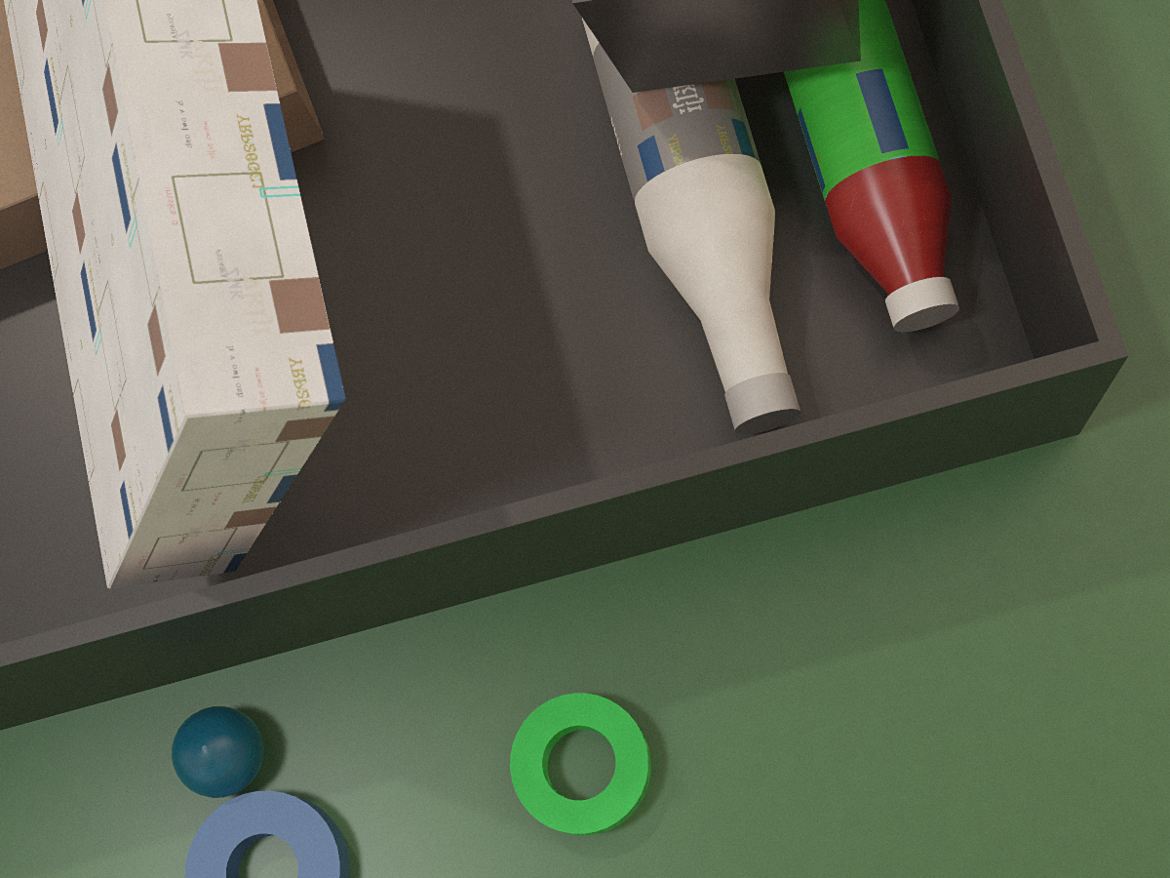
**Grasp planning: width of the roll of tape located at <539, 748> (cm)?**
I'd say 6.1cm.

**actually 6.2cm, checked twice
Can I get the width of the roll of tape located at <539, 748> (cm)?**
6.2cm wide.

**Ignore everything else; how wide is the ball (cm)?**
3.9cm wide.

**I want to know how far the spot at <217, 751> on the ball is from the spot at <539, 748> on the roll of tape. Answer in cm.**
It comes to 14.1cm.

